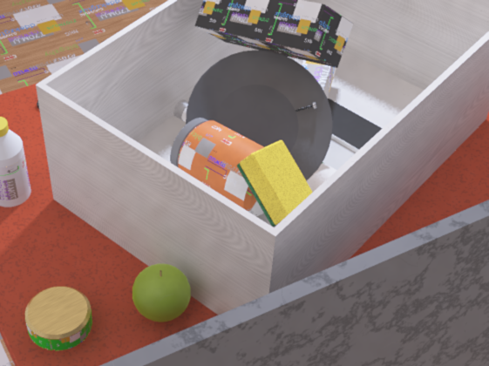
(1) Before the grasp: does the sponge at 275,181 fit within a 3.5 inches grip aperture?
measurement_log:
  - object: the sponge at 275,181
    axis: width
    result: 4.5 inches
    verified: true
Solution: nope
